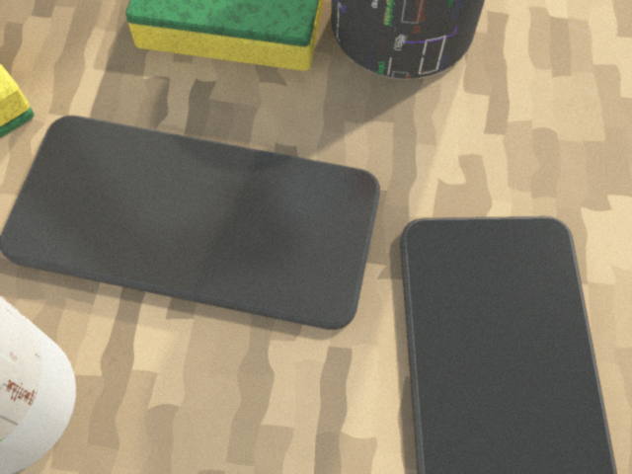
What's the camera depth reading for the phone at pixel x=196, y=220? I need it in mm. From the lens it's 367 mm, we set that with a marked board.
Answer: 367 mm.
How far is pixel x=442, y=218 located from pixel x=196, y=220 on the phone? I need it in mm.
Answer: 128 mm.
